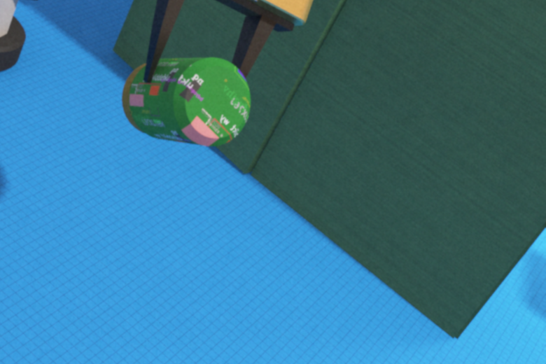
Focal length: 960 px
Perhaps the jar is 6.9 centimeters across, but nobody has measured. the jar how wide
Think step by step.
Distance from the camera ≈ 66.9 cm
Edges: (186, 58), (186, 143)
Apparent size = 143 - 58 = 85 px
Physical size = distance from the camera × apparent size / focal length = 66.9 × 85 / 960 = 5.9 cm
